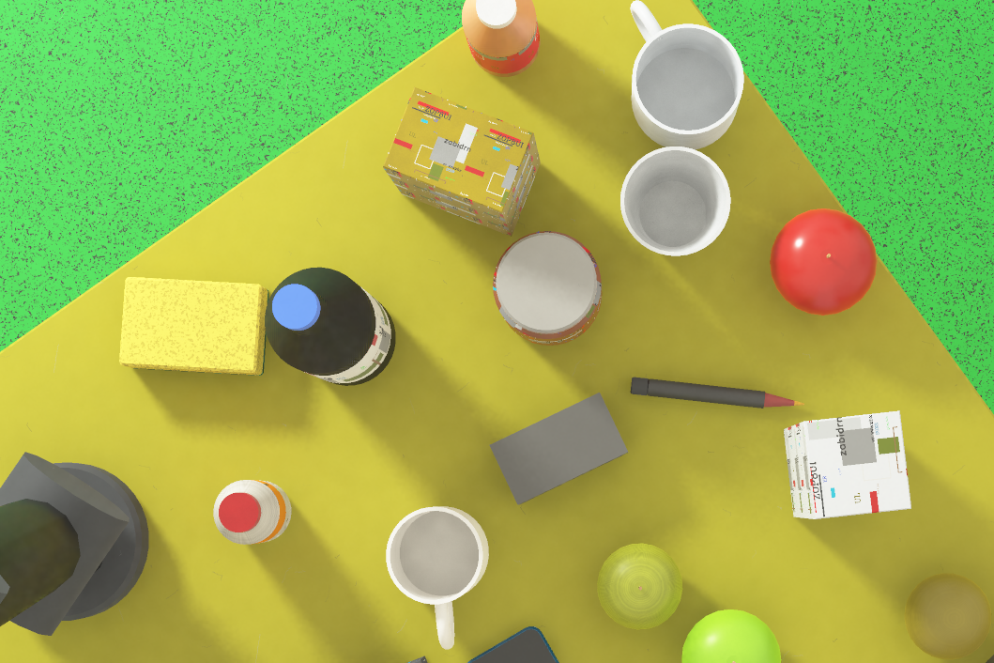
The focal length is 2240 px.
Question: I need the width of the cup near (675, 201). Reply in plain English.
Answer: Edge to edge, the cup near (675, 201) spans 0.08 m.

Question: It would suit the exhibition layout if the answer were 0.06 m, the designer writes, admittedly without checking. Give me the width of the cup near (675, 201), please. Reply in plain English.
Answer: In reality, the cup near (675, 201) is 0.08 m wide.

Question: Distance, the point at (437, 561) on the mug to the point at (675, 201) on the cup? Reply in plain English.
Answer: The point at (437, 561) on the mug and the point at (675, 201) on the cup are 0.34 m apart.

